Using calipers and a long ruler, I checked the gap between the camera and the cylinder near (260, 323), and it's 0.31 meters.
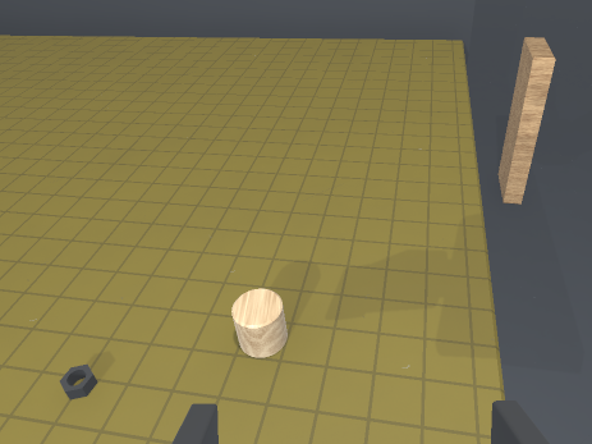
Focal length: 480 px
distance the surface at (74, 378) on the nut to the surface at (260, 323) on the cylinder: 0.13 meters
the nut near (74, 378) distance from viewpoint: 0.33 meters
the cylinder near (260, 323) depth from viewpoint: 0.31 meters
